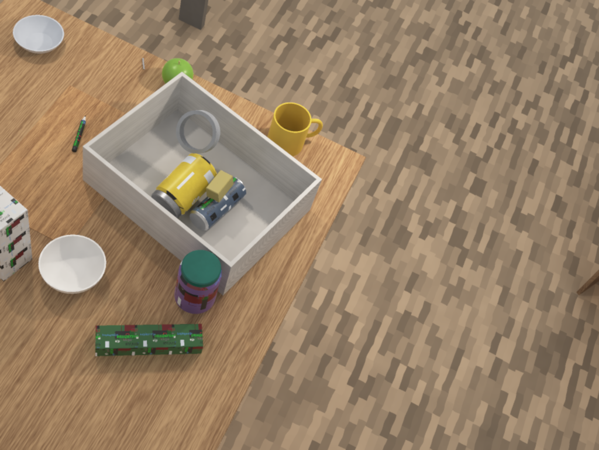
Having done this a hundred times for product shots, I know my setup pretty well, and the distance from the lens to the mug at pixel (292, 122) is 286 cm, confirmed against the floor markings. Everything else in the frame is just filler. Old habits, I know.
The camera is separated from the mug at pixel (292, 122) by 286 cm.
